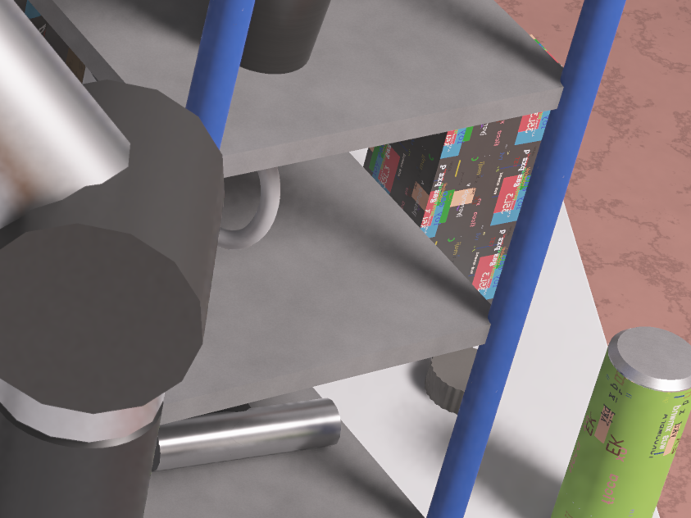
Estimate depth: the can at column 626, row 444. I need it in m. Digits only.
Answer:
1.85
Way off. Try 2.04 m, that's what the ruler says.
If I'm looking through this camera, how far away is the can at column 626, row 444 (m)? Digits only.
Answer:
2.04
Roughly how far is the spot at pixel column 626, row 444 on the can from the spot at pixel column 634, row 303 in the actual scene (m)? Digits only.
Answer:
2.06
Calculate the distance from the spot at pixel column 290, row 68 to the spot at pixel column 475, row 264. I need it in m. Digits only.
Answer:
0.43
